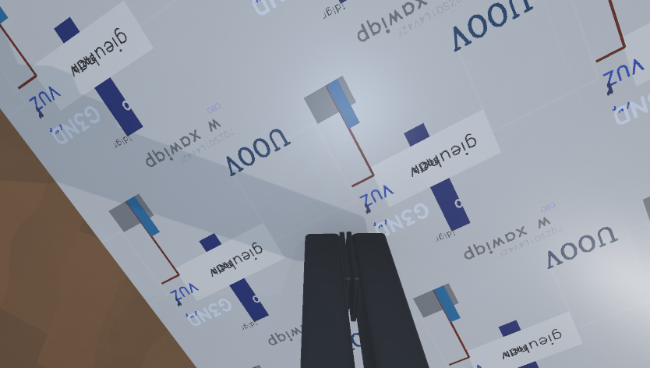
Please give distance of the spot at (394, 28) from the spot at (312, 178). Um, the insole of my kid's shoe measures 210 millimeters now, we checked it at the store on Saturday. 52 millimeters
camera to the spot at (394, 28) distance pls 93 millimeters
